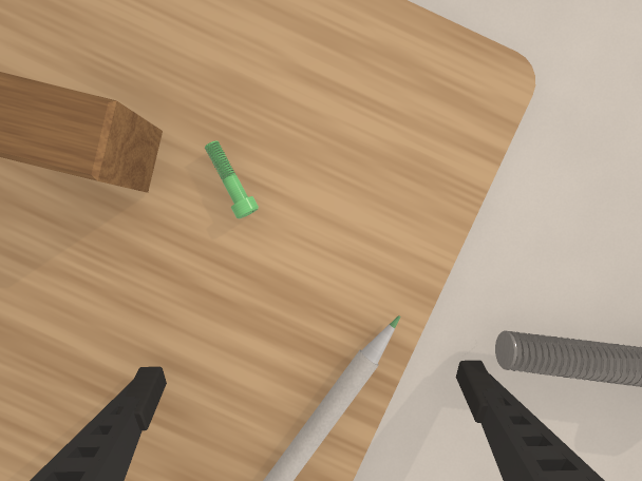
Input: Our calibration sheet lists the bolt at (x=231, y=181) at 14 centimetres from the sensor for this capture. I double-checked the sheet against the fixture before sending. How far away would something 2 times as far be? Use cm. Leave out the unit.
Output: 28
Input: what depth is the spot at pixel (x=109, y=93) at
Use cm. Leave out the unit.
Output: 14.6
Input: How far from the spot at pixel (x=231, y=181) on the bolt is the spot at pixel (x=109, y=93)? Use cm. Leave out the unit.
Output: 6.3
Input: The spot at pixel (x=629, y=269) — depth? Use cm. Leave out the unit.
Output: 15.5
